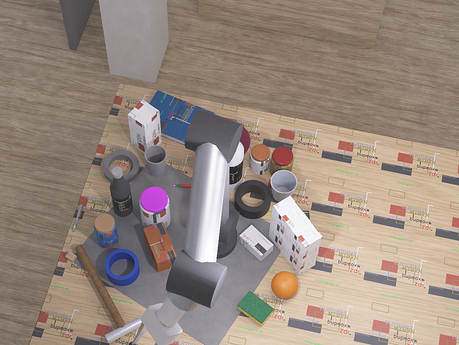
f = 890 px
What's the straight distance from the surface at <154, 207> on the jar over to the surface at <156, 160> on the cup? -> 0.26 meters
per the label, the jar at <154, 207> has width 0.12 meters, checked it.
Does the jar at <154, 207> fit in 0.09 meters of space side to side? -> No
